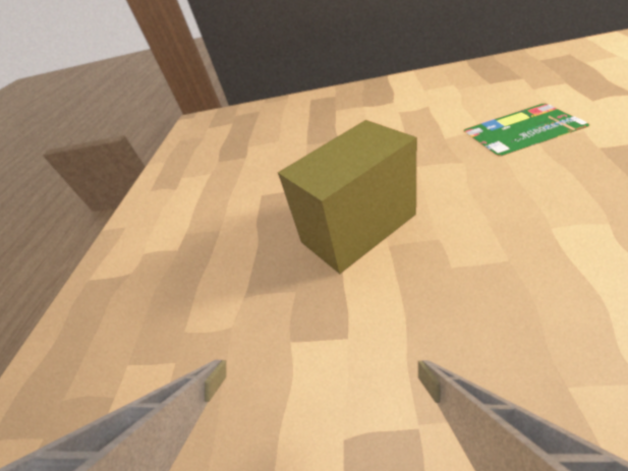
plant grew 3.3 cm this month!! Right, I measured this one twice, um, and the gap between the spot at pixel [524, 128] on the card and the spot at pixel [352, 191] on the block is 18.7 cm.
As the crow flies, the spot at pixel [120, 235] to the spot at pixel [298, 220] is 16.7 cm.
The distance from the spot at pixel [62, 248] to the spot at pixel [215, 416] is 158.6 cm.
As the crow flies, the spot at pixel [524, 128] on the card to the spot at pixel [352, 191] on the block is 18.7 cm.
